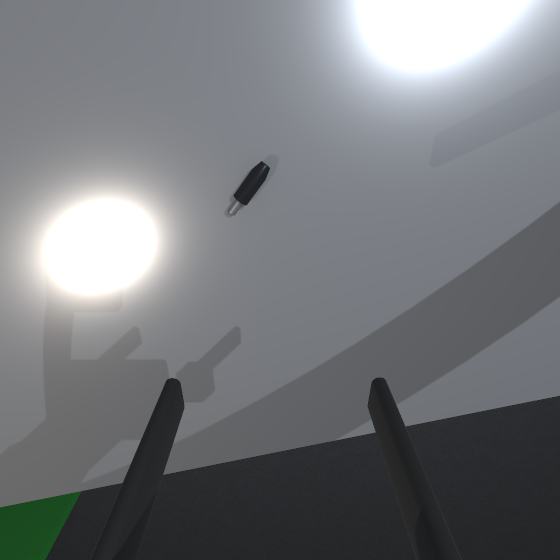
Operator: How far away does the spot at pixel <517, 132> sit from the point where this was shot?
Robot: around 7.4 inches
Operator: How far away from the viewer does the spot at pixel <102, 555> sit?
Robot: around 2.4 inches
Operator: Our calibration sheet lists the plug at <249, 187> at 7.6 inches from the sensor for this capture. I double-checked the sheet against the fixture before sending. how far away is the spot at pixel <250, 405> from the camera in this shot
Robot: around 11.4 inches
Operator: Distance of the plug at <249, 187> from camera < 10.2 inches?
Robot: yes
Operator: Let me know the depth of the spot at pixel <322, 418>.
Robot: around 11.7 inches
